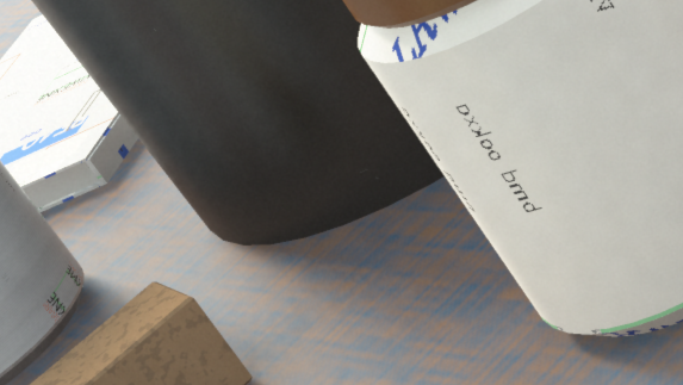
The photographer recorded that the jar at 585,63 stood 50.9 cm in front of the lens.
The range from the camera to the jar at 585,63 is 50.9 cm.
